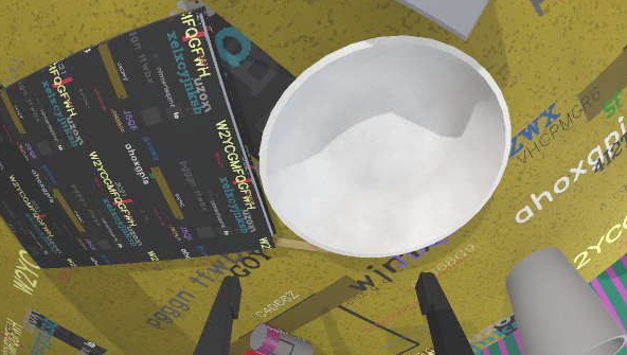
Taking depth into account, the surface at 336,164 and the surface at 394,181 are 3.5 cm apart.
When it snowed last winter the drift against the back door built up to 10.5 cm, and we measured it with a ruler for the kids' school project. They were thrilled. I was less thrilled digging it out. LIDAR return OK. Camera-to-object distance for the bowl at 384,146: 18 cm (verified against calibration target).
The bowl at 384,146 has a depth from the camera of 18 cm.
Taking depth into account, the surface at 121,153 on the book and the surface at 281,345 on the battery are 19.4 cm apart.
